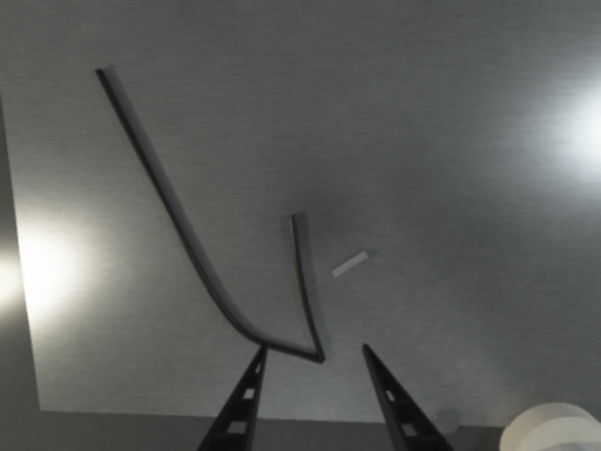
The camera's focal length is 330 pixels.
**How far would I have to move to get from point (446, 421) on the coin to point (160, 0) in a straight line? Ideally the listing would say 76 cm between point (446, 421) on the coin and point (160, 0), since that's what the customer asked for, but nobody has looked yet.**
41.9 cm

